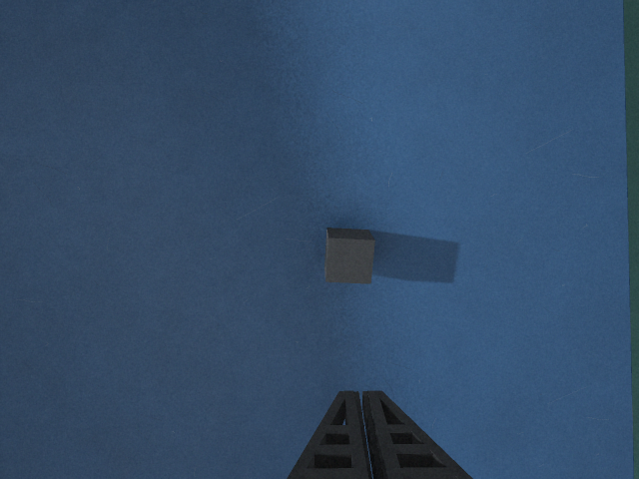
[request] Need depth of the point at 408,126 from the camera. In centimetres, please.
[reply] 21.6 centimeters.
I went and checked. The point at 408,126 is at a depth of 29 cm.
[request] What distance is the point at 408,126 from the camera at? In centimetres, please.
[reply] 29 centimeters.
